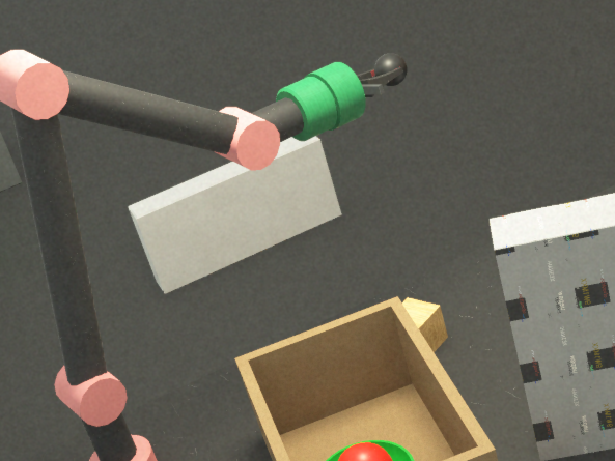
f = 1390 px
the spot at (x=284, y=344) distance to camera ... 1.57 m.
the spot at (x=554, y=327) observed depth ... 1.38 m.
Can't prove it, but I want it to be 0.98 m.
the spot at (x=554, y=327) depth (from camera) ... 1.38 m.
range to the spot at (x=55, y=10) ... 4.85 m.
